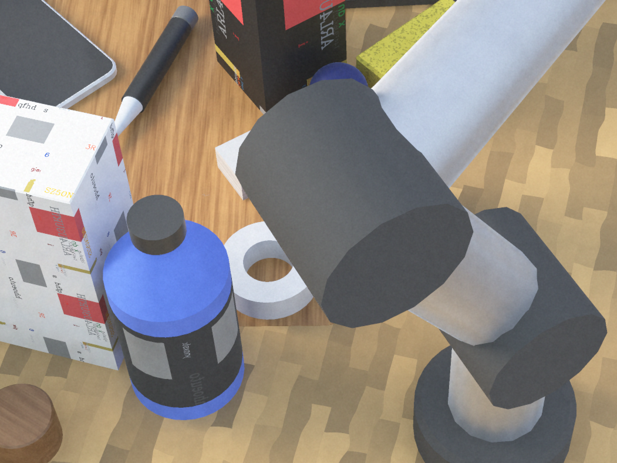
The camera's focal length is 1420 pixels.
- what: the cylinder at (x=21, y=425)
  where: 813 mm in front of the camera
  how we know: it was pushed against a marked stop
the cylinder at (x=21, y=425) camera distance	813 mm.
